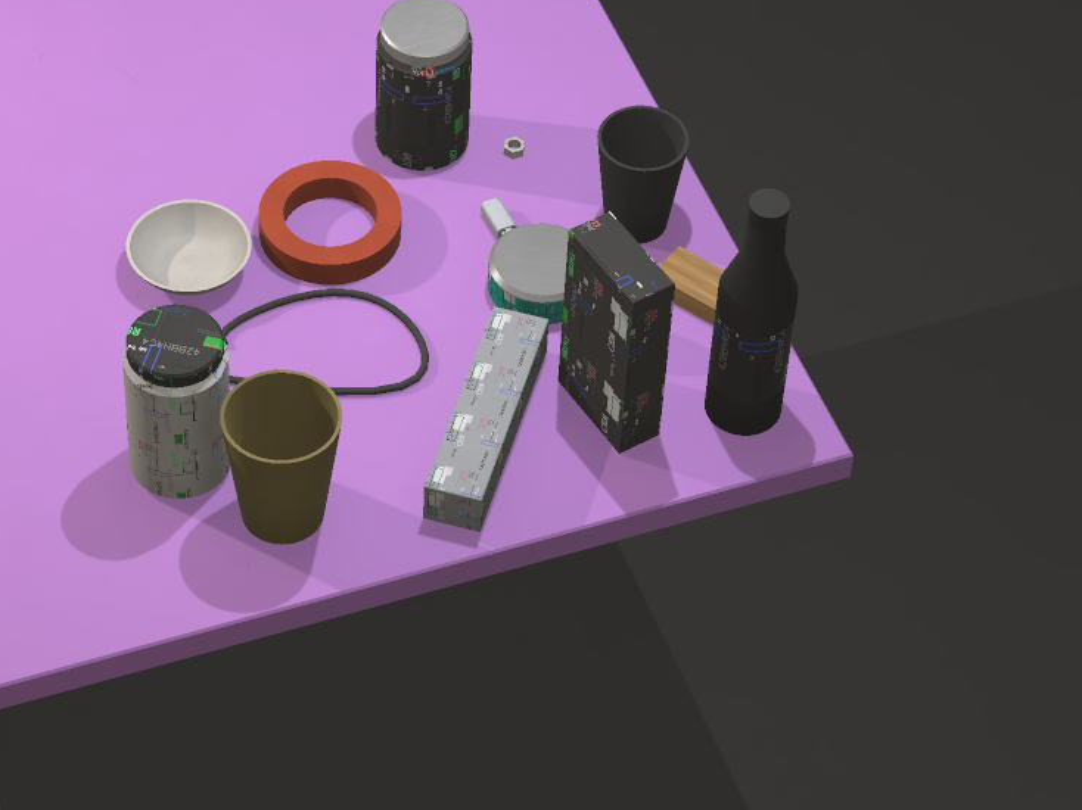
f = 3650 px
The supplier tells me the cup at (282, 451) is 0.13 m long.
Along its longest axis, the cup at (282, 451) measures 0.13 m.
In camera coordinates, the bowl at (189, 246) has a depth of 2.93 m.
